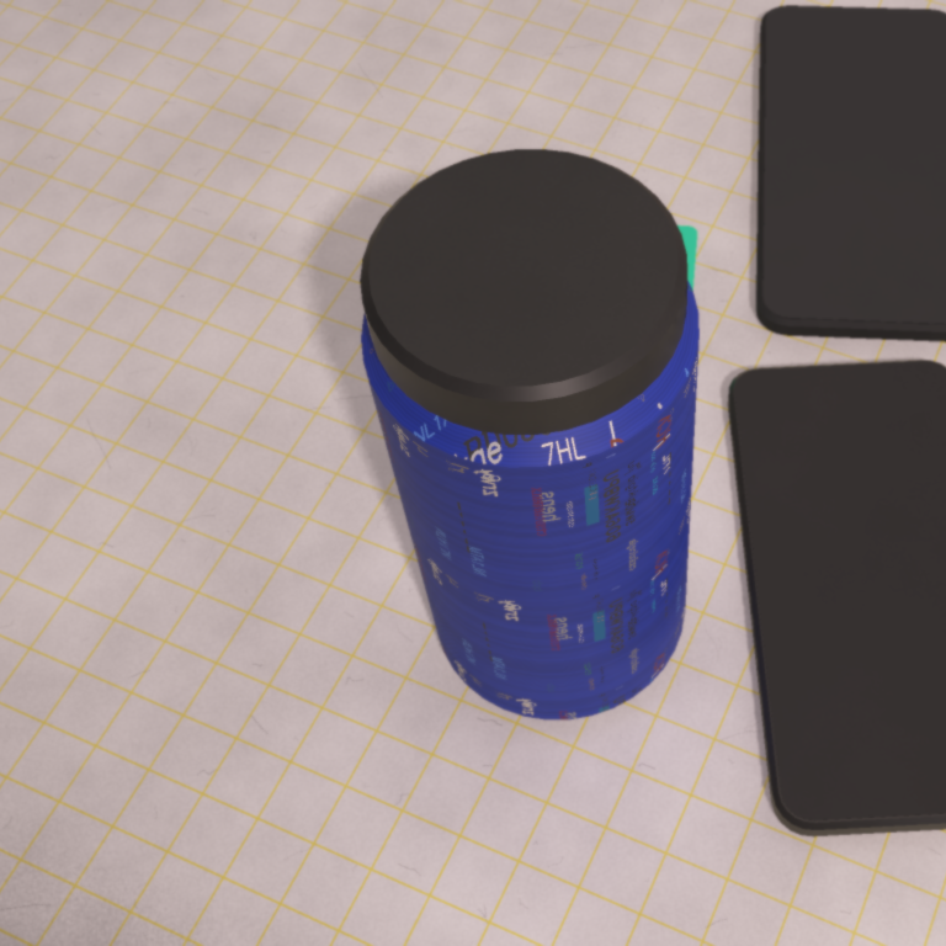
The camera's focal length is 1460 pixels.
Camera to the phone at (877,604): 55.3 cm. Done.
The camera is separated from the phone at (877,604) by 55.3 cm.
